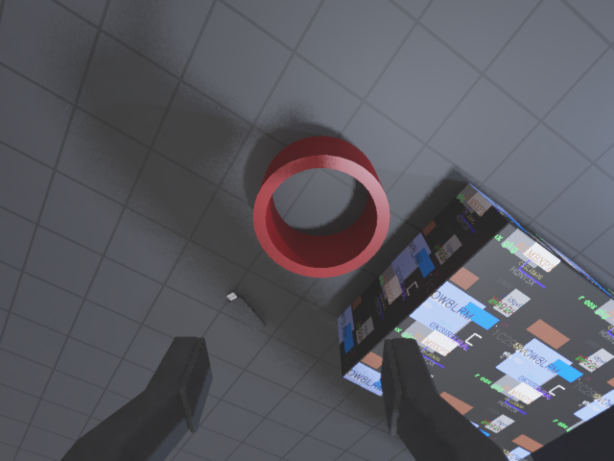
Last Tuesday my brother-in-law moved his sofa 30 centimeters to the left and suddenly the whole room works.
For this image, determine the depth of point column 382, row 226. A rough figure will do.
25 centimeters
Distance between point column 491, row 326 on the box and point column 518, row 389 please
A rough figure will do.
8 centimeters
